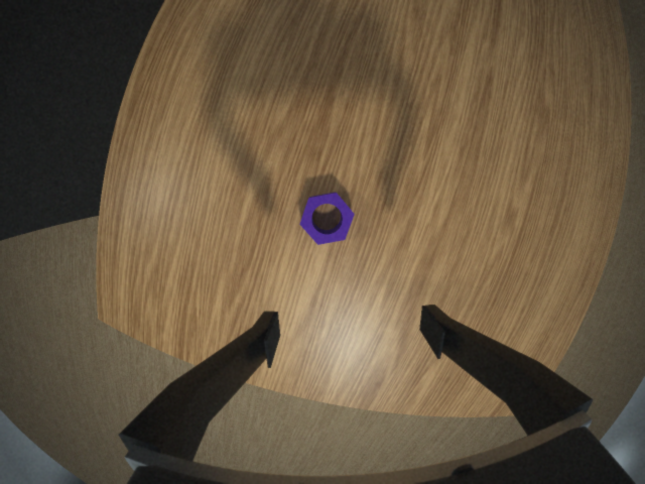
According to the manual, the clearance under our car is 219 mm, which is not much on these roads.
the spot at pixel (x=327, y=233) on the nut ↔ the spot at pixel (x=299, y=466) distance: 1806 mm
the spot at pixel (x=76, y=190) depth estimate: 412 mm
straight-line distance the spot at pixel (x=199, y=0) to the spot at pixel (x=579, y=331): 2154 mm
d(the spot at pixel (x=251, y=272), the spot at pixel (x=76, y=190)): 525 mm
